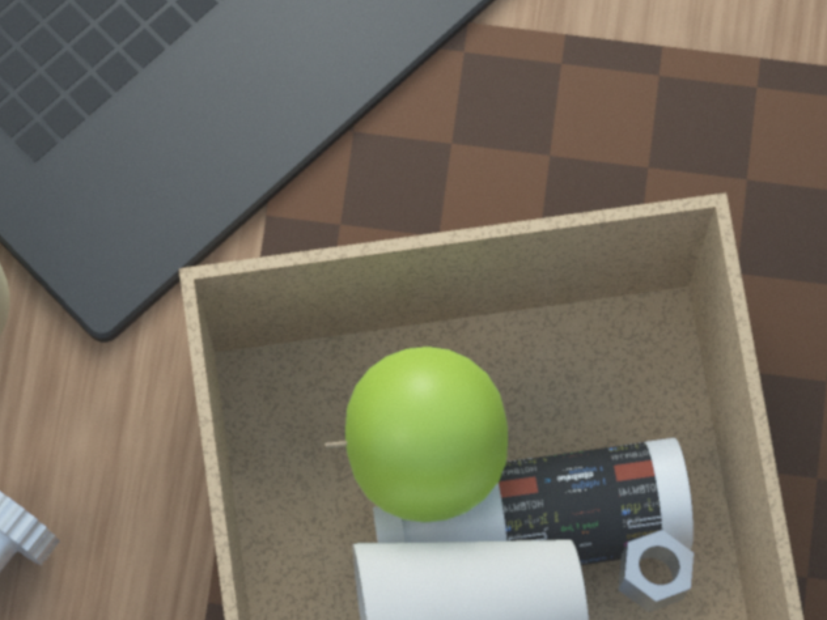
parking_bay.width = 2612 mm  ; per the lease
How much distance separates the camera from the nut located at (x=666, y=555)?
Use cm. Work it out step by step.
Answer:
Real size: about 3.6 cm
Edge pixels: (625, 549), (686, 594)
Size in pixels = sqrt((686 - 625)^2 + (594 - 549)^2) = 76 px
Focal length: about 2380 px
Depth = focal length * real size / size in pixels = 2380 * 3.6 / 76 = 112.7 cm
